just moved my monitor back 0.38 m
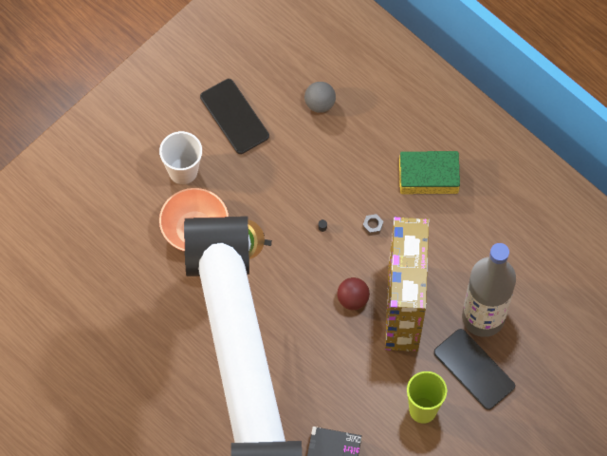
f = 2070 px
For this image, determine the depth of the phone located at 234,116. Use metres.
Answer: 3.76 m
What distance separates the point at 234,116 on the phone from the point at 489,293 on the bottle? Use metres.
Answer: 0.63 m
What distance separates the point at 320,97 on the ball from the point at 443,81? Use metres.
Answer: 0.24 m
